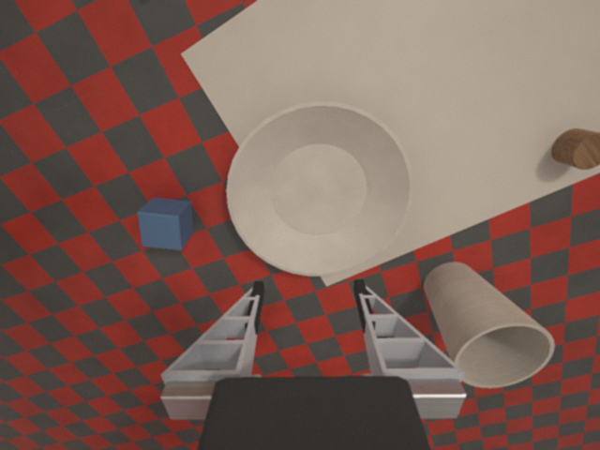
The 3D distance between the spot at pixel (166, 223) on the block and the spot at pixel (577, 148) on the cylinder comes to 32.5cm.
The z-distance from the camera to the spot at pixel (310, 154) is 23.9cm.
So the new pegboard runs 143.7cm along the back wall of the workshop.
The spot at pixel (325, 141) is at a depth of 23.2cm.
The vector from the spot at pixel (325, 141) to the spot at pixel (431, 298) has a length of 18.2cm.
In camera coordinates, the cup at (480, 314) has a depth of 22.2cm.
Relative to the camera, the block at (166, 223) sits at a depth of 23.6cm.
